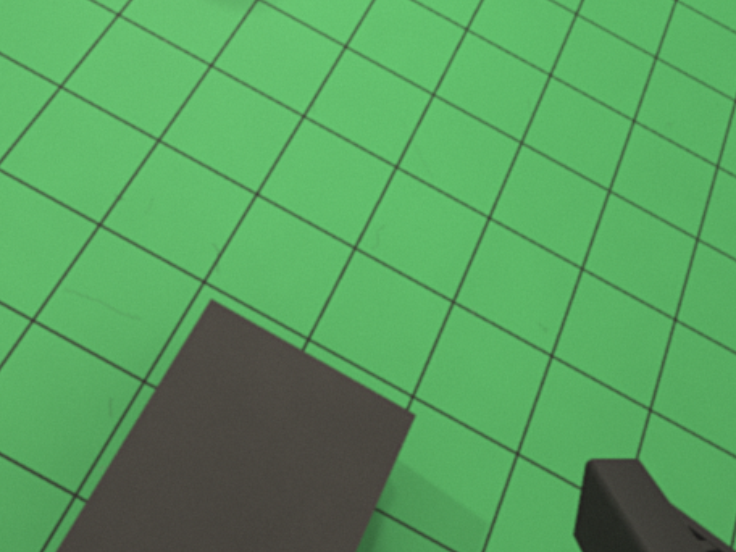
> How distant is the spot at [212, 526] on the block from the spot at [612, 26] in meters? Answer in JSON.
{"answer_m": 0.239}
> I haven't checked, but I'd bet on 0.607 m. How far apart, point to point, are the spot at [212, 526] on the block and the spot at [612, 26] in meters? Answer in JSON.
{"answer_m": 0.239}
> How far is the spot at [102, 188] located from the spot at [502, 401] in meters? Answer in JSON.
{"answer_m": 0.129}
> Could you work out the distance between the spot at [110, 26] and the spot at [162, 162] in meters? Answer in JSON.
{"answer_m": 0.05}
